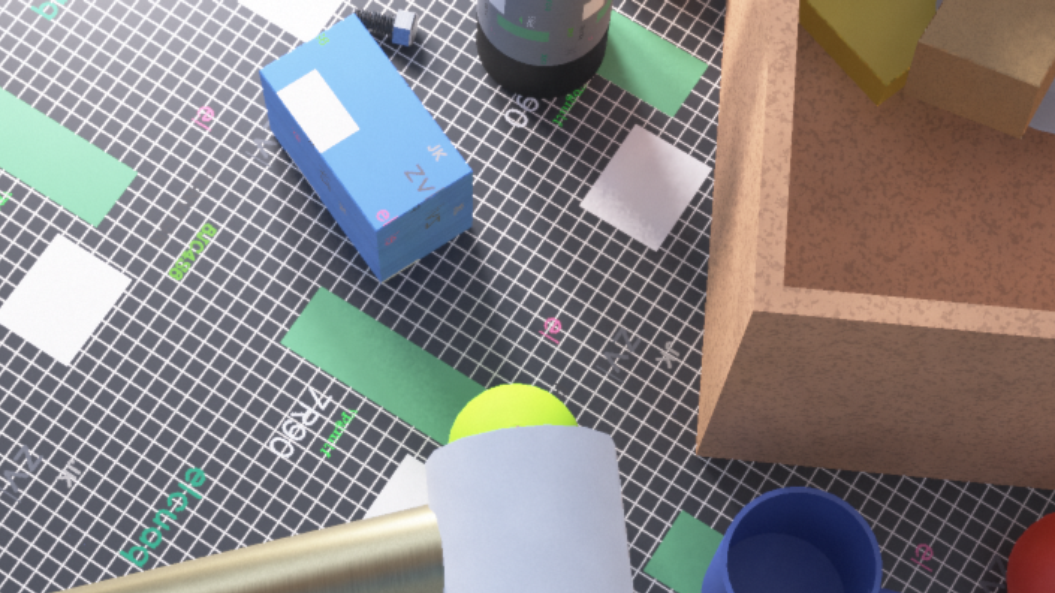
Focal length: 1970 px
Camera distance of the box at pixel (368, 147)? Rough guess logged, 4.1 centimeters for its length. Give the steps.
Actual size ≈ 13.1 cm
Edge pixels: (297, 48), (439, 245)
Apparent size = √((439 - 297)² + (245 - 48)²) = 243 px
Distance from the camera = focal length · actual size / apparent size = 1970 · 13.1 / 243 = 106.2 cm
